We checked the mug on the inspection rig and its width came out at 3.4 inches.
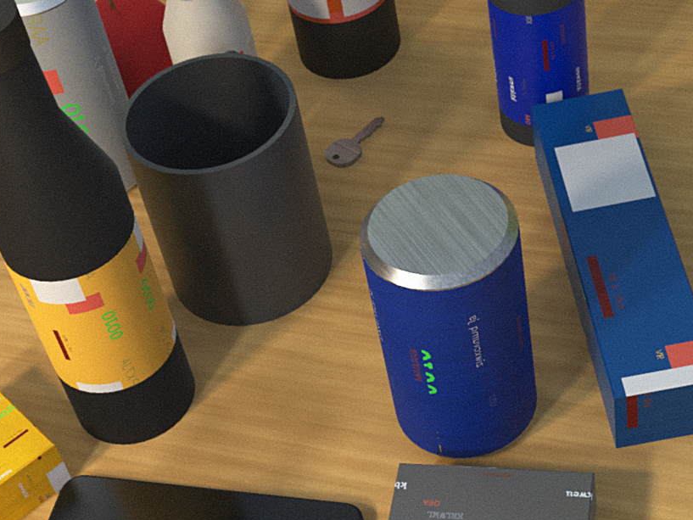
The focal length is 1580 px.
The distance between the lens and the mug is 30.2 inches.
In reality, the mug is 3.4 inches wide.
